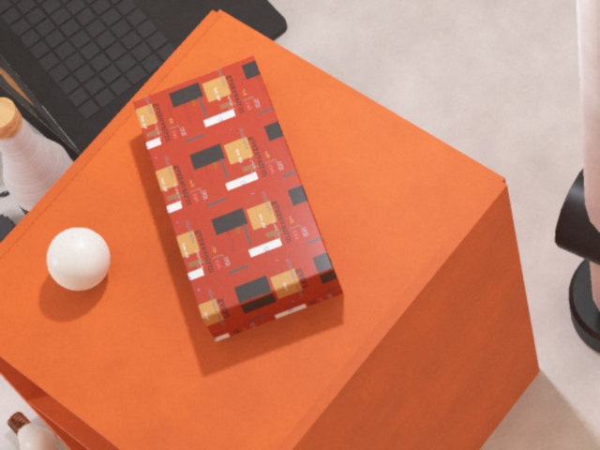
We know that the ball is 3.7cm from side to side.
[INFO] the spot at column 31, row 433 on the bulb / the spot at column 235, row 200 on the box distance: 37.2cm
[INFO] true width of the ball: 3.7cm
